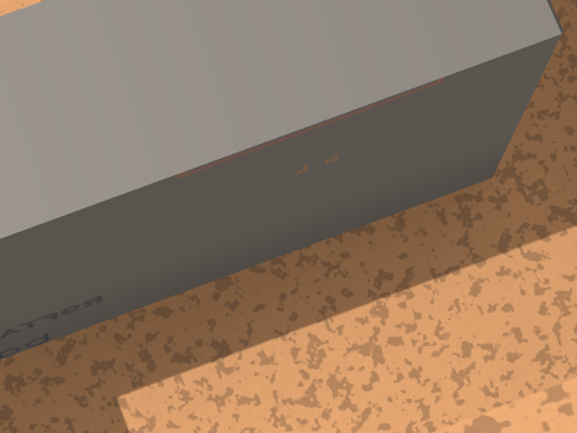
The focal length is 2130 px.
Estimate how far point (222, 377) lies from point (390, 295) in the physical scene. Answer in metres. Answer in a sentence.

The direct distance between point (390, 295) and point (222, 377) works out to 0.04 m.

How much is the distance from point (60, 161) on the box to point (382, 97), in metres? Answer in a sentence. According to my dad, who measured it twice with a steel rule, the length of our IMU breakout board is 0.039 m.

The distance from point (60, 161) on the box to point (382, 97) is 0.057 m.

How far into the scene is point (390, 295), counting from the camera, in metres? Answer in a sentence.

Point (390, 295) is at a depth of 0.455 m.

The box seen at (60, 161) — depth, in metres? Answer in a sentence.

Seen from the camera, the box seen at (60, 161) lies at a depth of 0.367 m.

